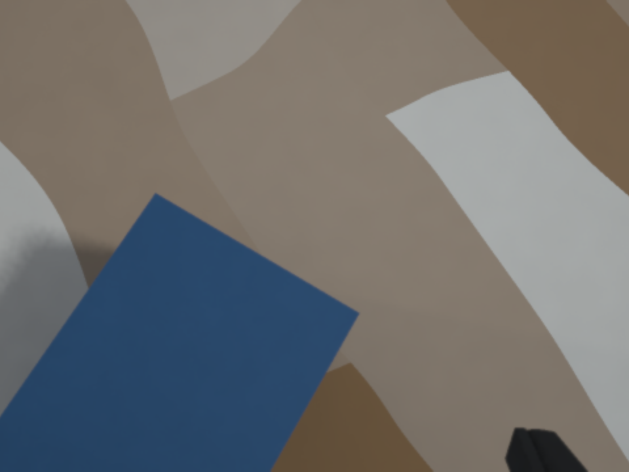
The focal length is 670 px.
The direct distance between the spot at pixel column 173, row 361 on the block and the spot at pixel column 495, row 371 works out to 9 cm.
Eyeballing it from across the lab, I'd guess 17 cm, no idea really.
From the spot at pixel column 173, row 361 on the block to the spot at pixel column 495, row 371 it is 9 cm.
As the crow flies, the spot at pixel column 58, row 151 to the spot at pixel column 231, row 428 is 10 cm.
